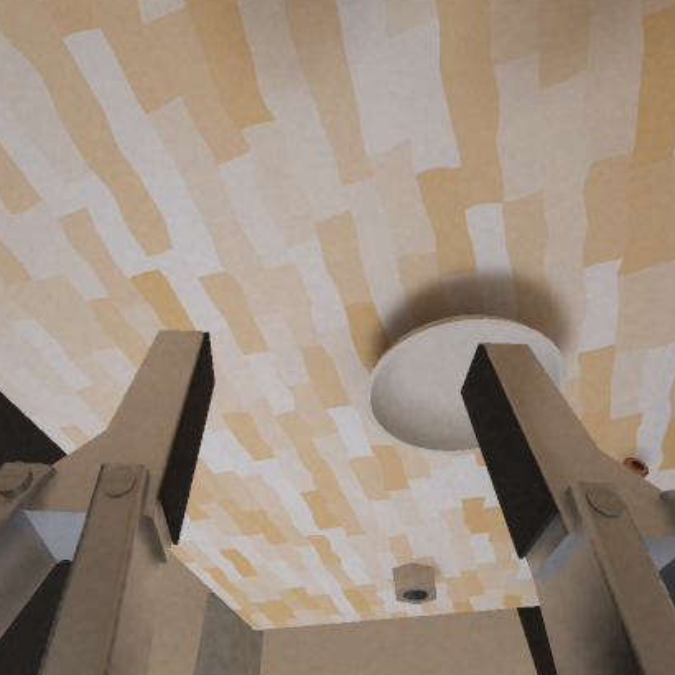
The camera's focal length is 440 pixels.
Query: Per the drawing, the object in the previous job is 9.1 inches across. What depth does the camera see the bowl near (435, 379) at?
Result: 9.5 inches
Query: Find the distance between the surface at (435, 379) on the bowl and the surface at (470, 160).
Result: 4.5 inches
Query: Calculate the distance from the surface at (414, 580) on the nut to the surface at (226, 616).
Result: 102.2 inches
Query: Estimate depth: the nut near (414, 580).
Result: 14.7 inches
